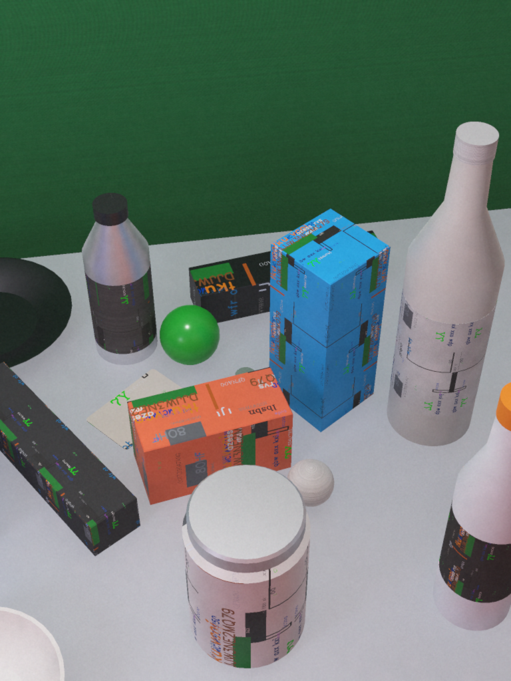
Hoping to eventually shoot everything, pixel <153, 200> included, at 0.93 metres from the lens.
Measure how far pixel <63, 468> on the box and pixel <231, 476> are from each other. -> About 0.193 metres.
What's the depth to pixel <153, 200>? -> About 1.232 metres.
